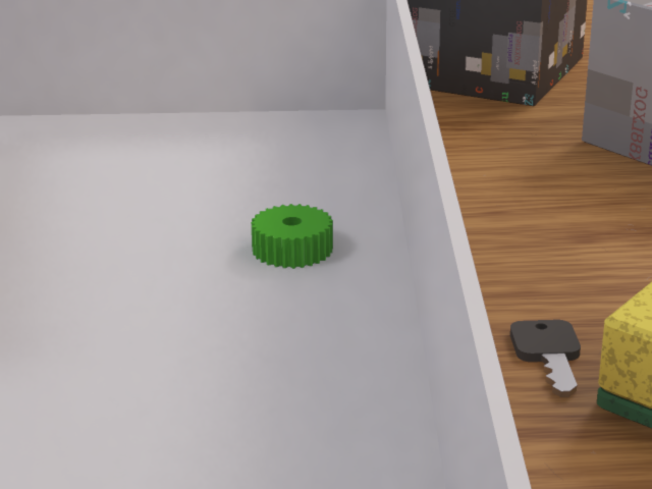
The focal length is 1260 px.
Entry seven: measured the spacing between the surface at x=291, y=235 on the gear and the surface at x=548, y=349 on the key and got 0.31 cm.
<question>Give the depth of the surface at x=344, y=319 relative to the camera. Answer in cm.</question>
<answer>That's 43 cm.</answer>
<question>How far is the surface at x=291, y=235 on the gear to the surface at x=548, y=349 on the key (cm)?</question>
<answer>I think there's been a mix-up: it looks like 10 cm, not 0.31 cm.</answer>
